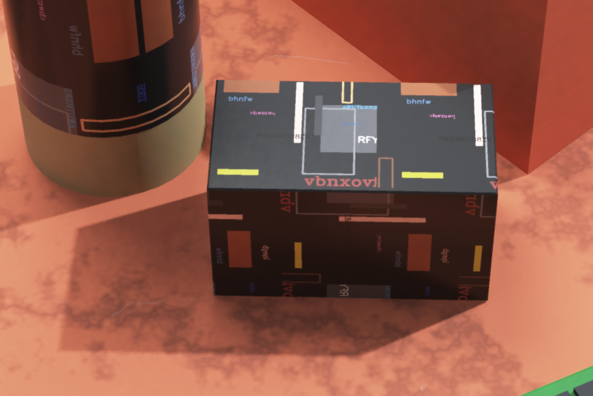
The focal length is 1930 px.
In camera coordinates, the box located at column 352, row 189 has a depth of 811 mm.
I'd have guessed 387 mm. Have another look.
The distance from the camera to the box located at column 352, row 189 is 811 mm.
